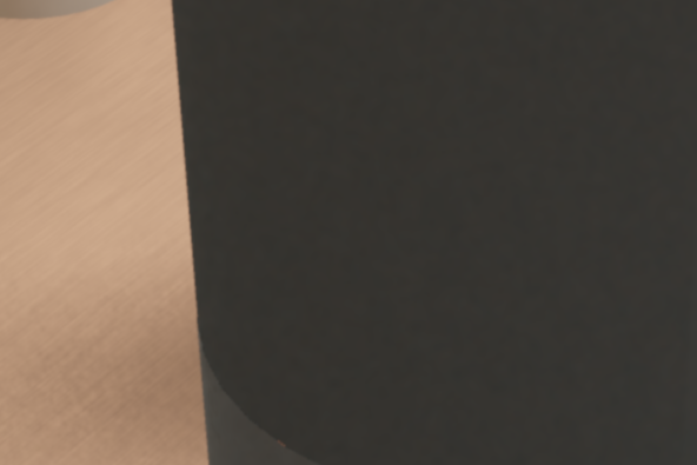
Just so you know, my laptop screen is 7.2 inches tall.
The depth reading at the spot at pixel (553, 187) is 11.3 inches.
